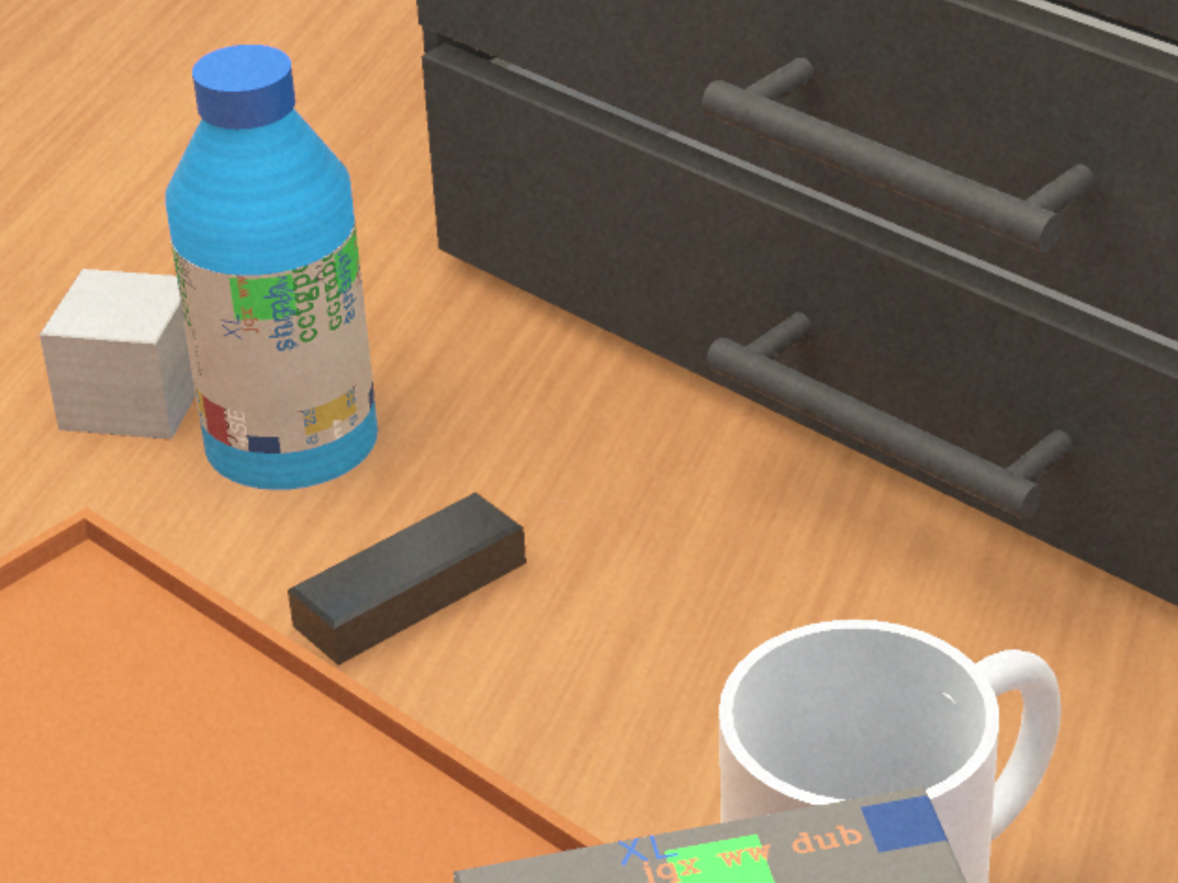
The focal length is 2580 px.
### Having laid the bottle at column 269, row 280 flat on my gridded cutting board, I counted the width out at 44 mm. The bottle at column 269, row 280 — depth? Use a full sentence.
The depth of the bottle at column 269, row 280 is 623 mm.

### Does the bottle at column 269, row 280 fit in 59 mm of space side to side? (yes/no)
yes

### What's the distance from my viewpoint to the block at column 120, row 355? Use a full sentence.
In camera coordinates, the block at column 120, row 355 has a depth of 664 mm.

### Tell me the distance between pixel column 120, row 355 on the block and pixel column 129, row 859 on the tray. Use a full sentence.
In the real scene, pixel column 120, row 355 on the block and pixel column 129, row 859 on the tray are separated by 159 mm, point to point.

